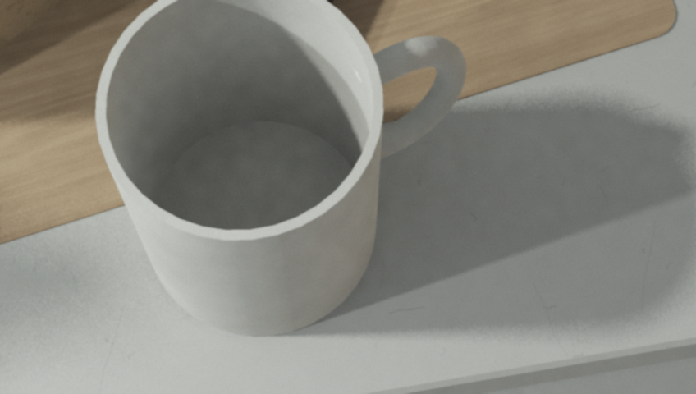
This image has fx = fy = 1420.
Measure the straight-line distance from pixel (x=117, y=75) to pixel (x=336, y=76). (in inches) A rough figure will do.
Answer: ~3 inches
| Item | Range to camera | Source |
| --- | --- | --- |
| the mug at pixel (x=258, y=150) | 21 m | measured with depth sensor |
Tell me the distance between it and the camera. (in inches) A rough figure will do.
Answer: 21 m can't be right. It looks like about 21 inches.
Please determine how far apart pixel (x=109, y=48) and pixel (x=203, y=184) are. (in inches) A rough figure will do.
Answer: ~3 inches
